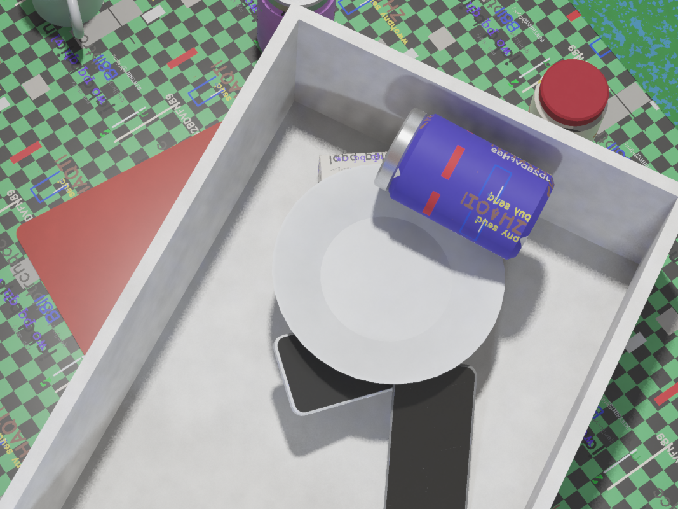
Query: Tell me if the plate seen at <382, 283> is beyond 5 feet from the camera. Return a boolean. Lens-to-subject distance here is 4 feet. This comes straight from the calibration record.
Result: False
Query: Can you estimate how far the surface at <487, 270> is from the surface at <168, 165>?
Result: Roughly 0.8 feet
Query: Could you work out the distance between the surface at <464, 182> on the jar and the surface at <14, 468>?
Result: Roughly 1.2 feet
